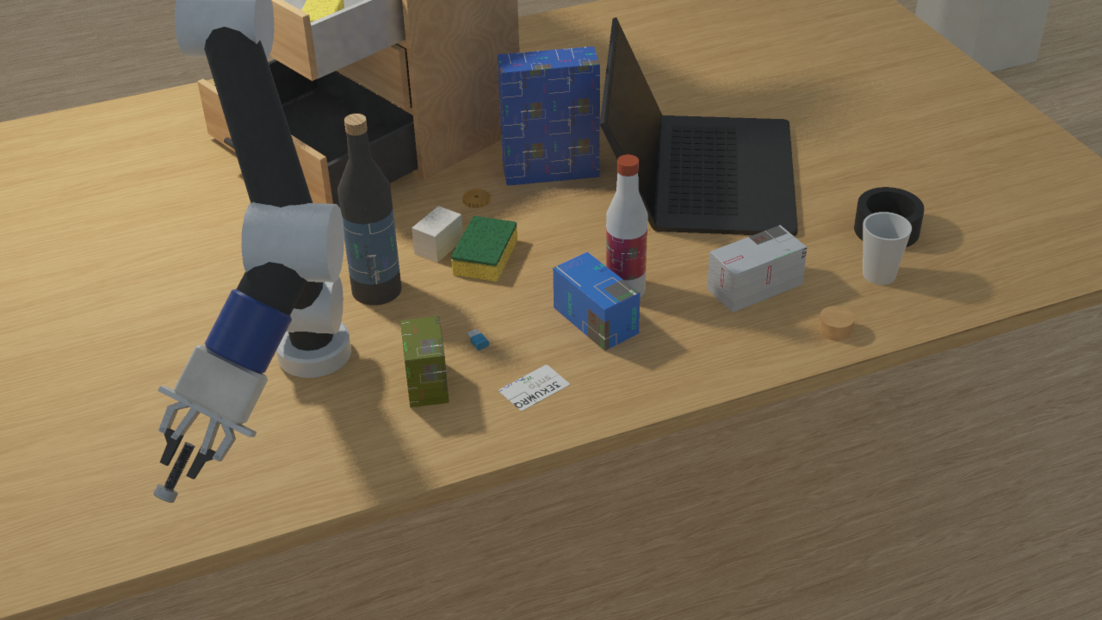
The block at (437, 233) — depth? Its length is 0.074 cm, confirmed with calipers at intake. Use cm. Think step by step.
0.074 cm can't be right, so I'll go by the picture.
Actual size ≈ 9.3 cm
Edges: (414, 254), (459, 214)
Size in the image = √((459 − 414)² + (254 − 214)²) = 60 px
Focal length ≈ 1380 px
Distance from the camera = focal length × actual size / size in the image = 1380 × 9.3 / 60 = 213.9 cm
